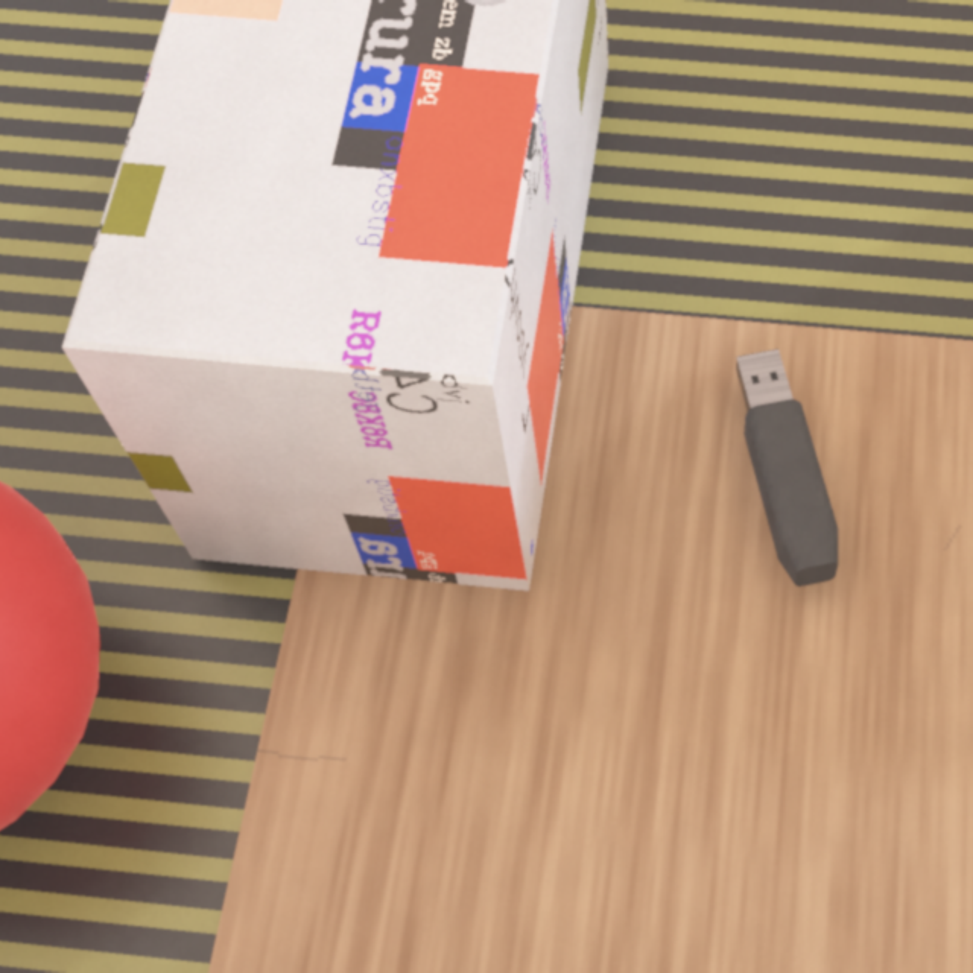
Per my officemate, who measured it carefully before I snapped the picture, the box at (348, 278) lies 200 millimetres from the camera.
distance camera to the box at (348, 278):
200 millimetres.
